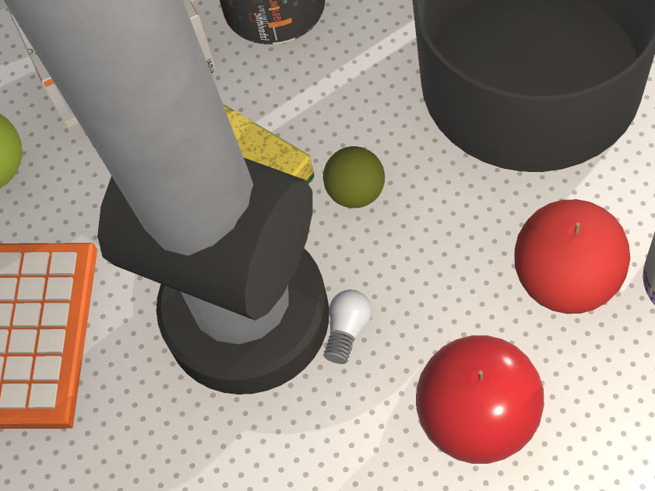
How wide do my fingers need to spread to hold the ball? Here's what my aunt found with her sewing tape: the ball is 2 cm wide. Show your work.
Physical span = 2.0 cm (as stated)
There's nothing to calculate: the width is 2.0 cm.
